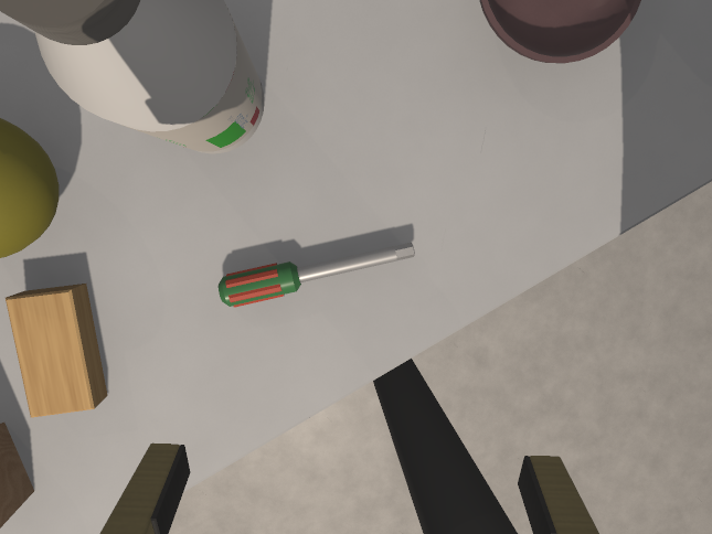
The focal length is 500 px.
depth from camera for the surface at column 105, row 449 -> 27.7 centimeters
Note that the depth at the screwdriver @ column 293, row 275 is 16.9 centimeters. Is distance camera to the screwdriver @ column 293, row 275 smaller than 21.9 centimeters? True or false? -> true
